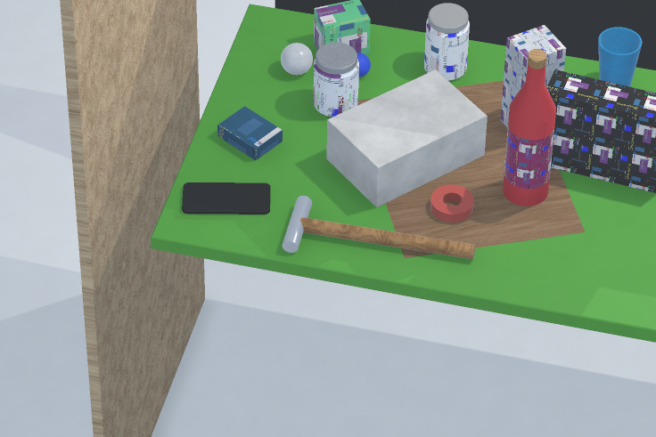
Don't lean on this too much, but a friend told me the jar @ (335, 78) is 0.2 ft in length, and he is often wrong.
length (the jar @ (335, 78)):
0.4 ft.
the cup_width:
0.2 ft.
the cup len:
0.3 ft.
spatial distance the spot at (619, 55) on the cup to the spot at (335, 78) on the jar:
1.6 ft.
